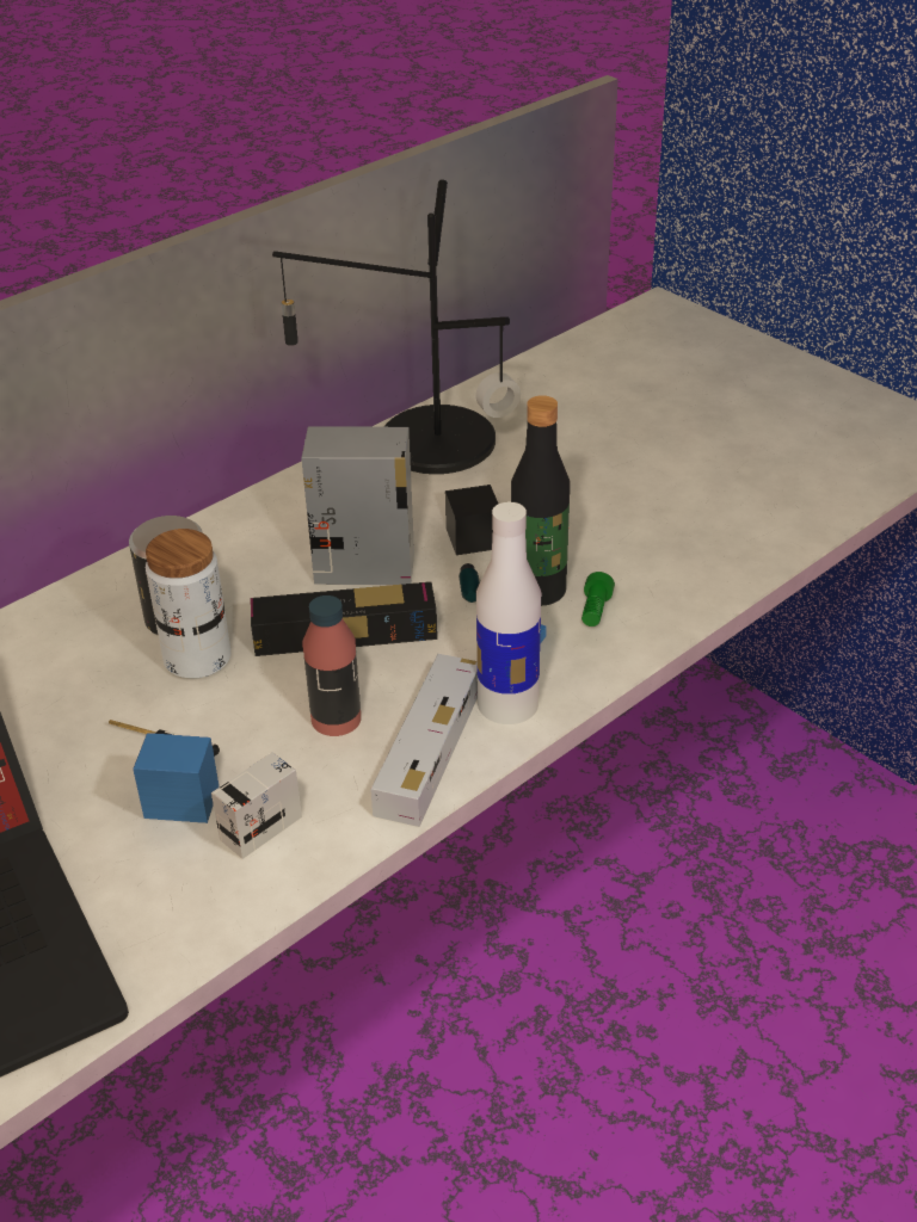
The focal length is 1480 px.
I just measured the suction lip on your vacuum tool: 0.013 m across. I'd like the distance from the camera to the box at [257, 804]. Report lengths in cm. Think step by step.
True span ≈ 8.1 cm
Edges: (219, 831), (296, 779)
Apparent span = sqrt((296 - 219)^2 + (831 - 779)^2) = 93 px
Distance = focal length * true span / apparent span = 1480 * 8.1 / 93 = 128.9 cm
